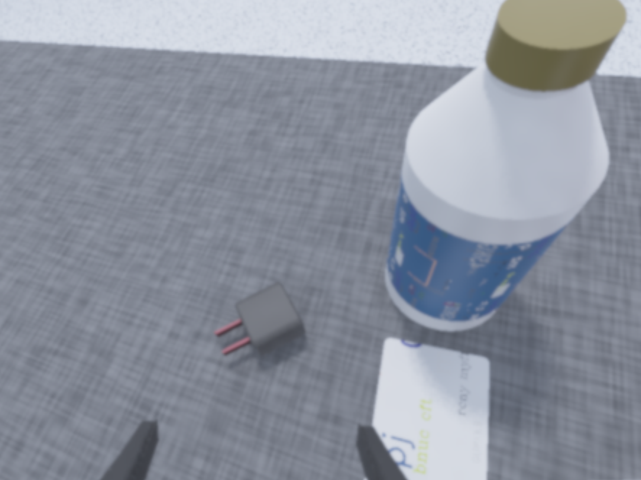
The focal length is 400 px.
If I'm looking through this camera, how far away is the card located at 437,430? 21.2 centimeters
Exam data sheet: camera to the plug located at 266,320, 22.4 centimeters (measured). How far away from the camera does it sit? 22.4 centimeters
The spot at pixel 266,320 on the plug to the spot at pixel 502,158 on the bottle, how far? 14.2 centimeters
